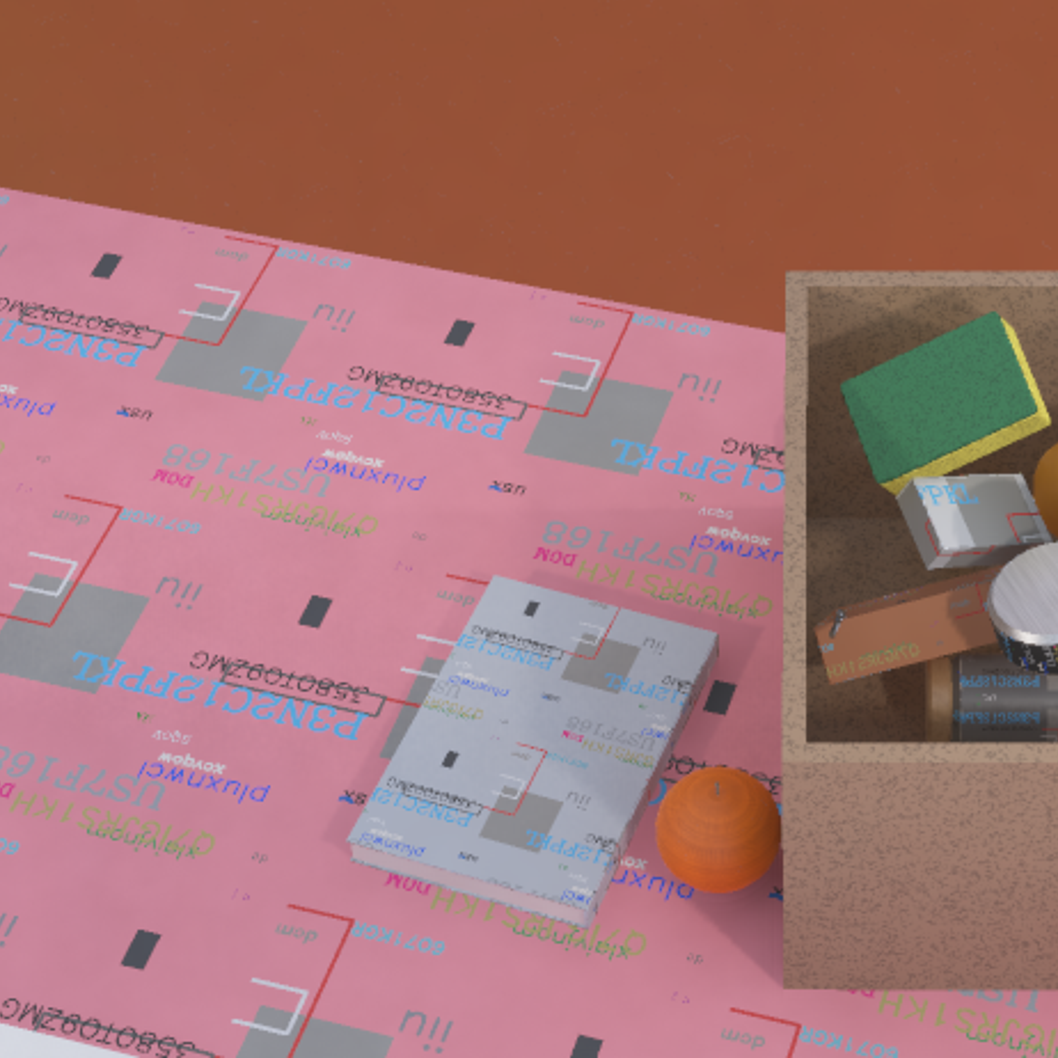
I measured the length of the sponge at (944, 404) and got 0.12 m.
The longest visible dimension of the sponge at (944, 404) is 0.12 m.
